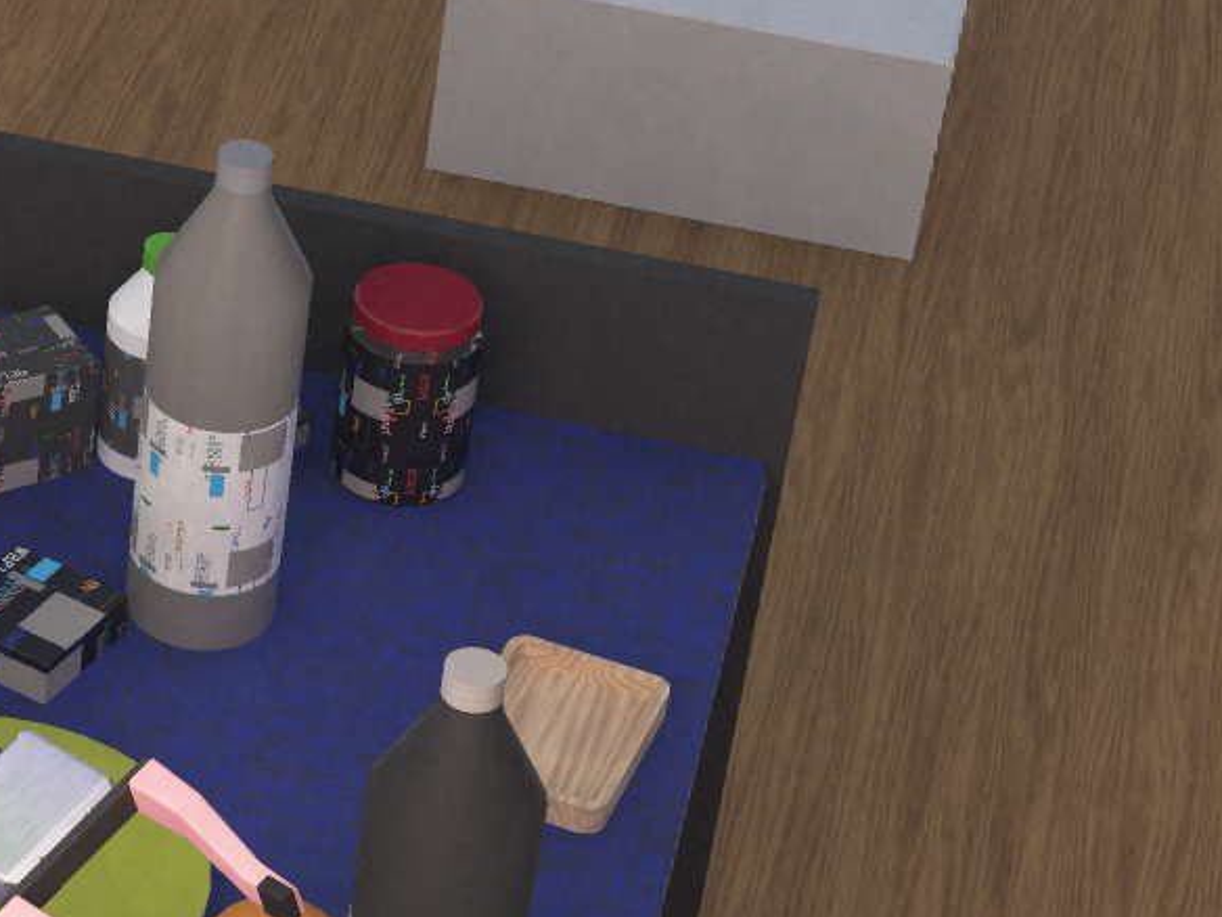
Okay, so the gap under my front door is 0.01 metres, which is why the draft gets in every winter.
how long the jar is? I'd put the jar at 0.15 metres.
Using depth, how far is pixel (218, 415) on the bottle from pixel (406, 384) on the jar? roughly 0.2 metres
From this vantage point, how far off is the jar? About 2.81 metres from the camera.
